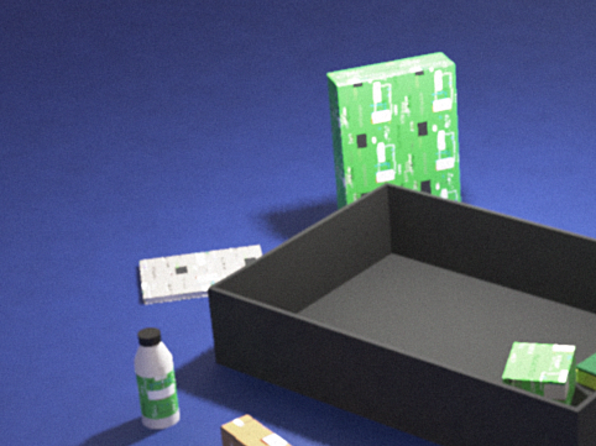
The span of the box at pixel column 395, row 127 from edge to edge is 0.19 metres.
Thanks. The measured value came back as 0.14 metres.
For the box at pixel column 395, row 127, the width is 0.14 metres.
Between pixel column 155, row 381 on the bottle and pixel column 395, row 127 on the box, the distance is 0.44 metres.
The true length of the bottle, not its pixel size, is 0.1 metres.
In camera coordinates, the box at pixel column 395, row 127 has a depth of 1.99 metres.
